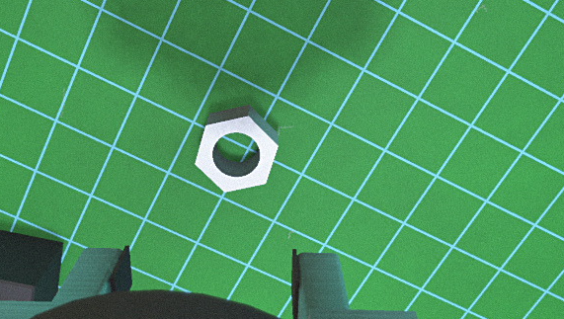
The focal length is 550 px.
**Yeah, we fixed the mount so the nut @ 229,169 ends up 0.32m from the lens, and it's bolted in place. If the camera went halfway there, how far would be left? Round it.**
0.16m.

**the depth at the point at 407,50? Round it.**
0.31m.

